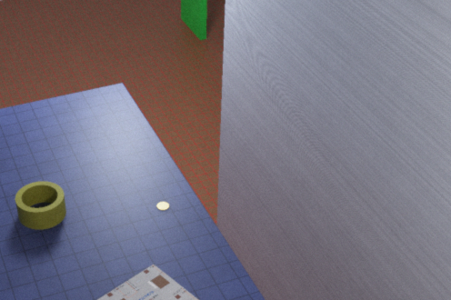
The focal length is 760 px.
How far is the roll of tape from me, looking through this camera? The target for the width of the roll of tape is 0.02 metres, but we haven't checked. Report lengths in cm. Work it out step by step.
Physical size ≈ 9.8 cm
Edges: (17, 209), (65, 201)
Size in pixels = √((65 − 17)² + (209 − 201)²) = 49 px
Depth = focal length × physical size / size in pixels = 760 × 9.8 / 49 = 152.0 cm
